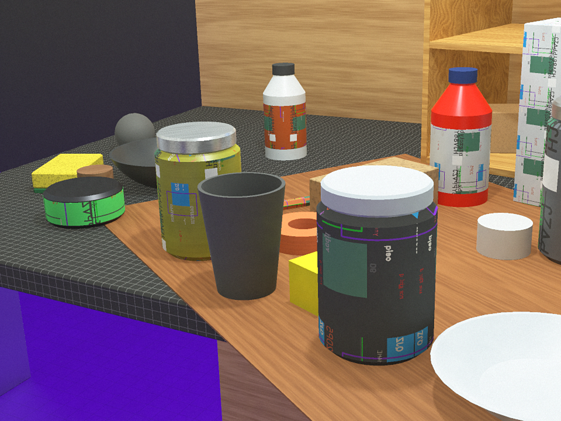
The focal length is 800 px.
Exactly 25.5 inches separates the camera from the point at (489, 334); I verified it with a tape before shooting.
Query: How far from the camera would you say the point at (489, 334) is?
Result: It's 25.5 inches away.
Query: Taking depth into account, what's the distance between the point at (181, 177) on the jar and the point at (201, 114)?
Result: It comes to 31.6 inches.
